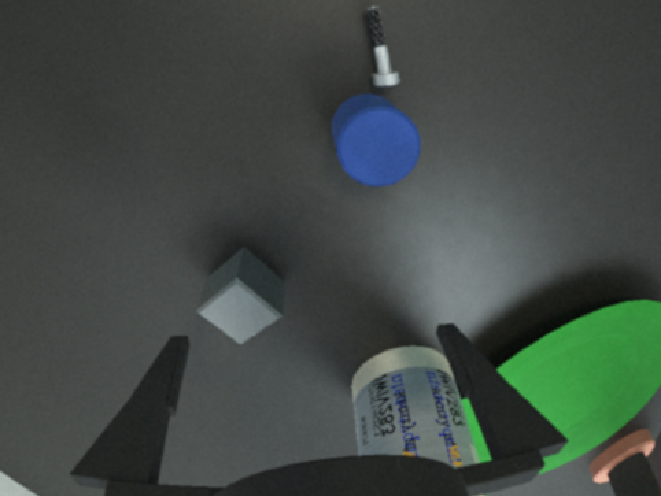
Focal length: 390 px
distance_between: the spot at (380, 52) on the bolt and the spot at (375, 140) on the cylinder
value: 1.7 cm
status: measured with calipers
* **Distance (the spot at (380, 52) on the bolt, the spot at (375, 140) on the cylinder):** 1.7 cm
